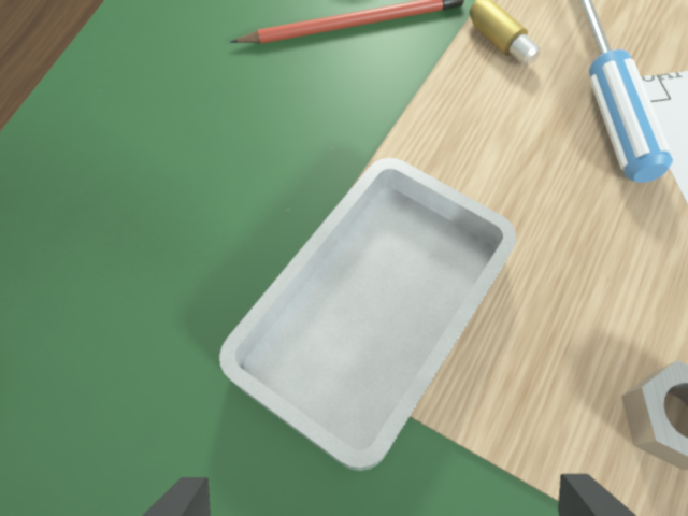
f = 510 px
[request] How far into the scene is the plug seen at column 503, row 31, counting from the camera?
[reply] 26.6 centimeters.
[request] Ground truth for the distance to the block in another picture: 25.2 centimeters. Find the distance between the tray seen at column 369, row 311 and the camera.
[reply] 21.3 centimeters.
